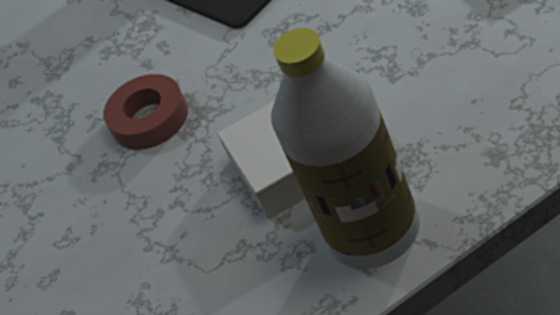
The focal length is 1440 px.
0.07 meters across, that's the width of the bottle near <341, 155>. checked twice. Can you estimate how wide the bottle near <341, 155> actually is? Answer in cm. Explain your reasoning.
Real span ≈ 7.0 cm (your figure)
So the width is 7.0 cm.
